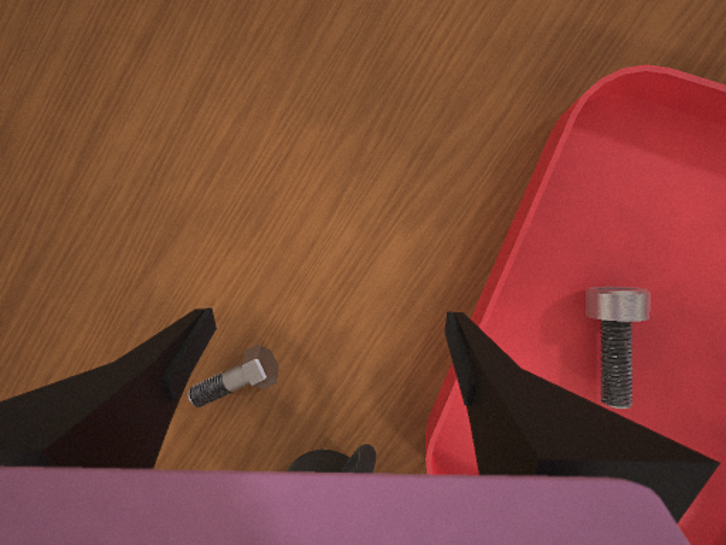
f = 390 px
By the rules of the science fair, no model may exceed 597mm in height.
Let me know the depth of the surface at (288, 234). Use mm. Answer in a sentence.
It's 265mm away.
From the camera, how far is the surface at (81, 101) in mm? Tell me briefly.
Depth: 282mm.
